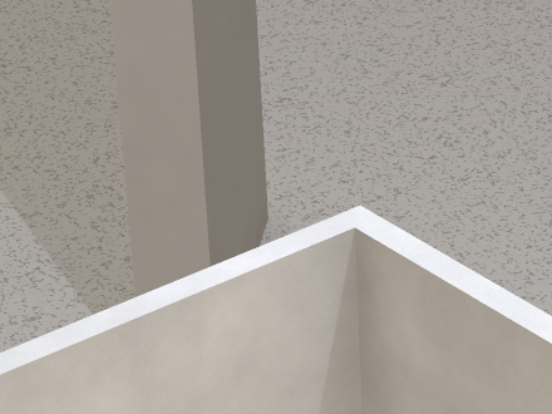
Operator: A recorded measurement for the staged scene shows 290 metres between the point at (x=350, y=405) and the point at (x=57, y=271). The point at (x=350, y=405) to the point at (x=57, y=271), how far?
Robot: 290 metres can't be right. It looks like about 1.8 metres.
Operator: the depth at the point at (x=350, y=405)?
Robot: ~1.22 metres
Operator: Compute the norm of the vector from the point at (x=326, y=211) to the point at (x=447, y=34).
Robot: ~0.45 metres
